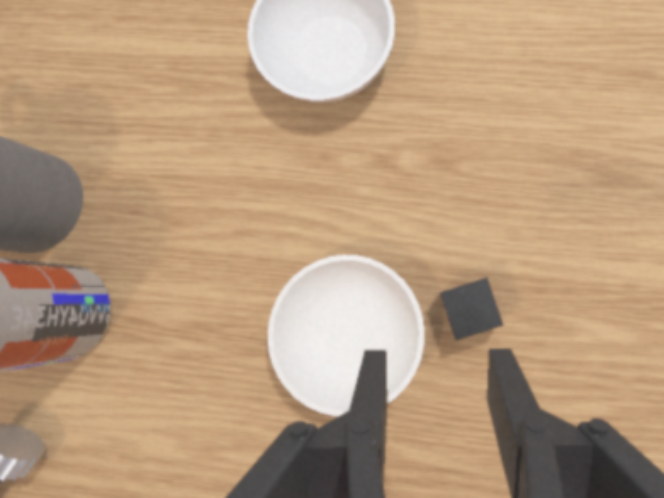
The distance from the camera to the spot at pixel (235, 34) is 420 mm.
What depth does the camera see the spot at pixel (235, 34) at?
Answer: You said it's 420 mm.
